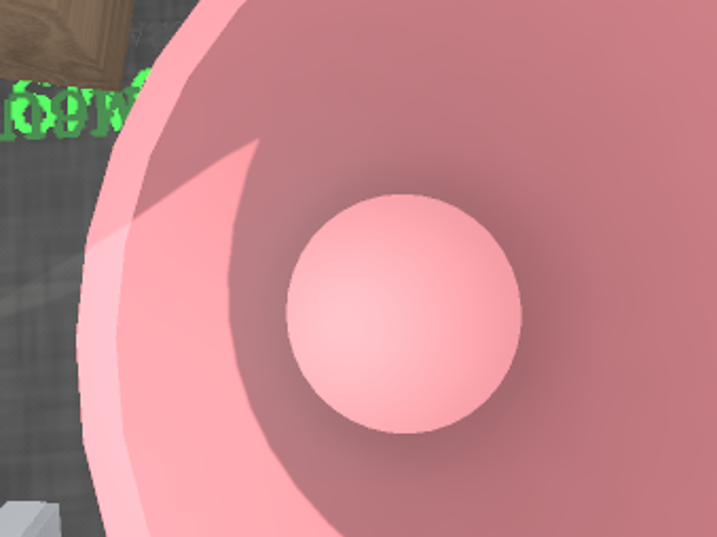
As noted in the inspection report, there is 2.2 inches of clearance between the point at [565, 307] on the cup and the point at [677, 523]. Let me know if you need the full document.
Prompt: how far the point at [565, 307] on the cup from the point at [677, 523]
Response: 2.2 inches

